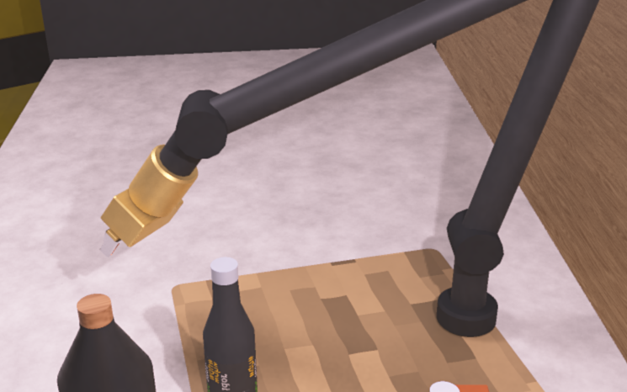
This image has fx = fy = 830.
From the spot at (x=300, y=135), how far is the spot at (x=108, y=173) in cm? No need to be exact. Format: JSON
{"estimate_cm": 41}
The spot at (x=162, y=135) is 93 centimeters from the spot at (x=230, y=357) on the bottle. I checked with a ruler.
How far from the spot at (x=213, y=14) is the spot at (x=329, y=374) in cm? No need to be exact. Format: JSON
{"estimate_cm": 135}
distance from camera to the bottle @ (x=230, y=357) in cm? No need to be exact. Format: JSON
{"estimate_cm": 94}
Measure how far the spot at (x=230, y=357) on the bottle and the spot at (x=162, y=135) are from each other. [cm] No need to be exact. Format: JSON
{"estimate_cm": 93}
